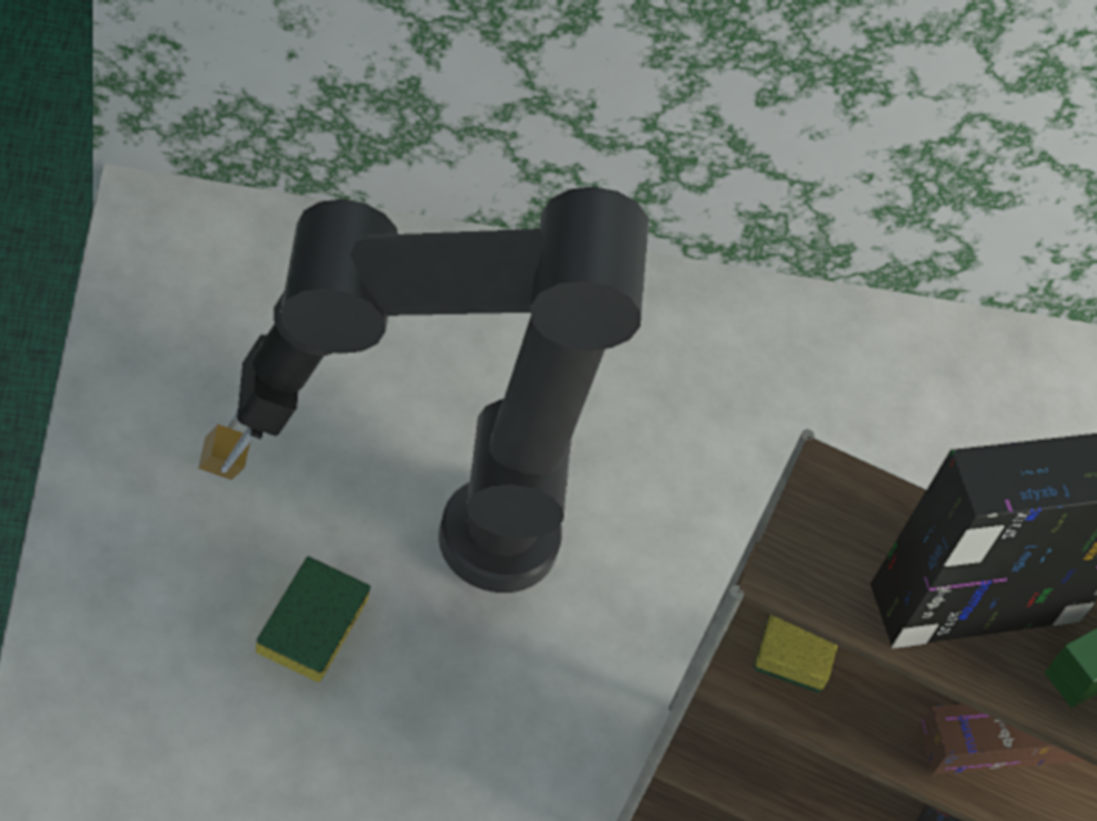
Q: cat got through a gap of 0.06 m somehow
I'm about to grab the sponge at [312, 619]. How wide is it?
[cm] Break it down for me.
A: Depth ≈ 223.9 cm
Endpoints: (280, 600), (345, 637)
Size in pixels = √((345 - 280)² + (637 - 600)²) = 75 px
Focal length ≈ 2250 px
Physical size = depth · size in pixels / focal length = 223.9 · 75 / 2250 = 7.5 cm
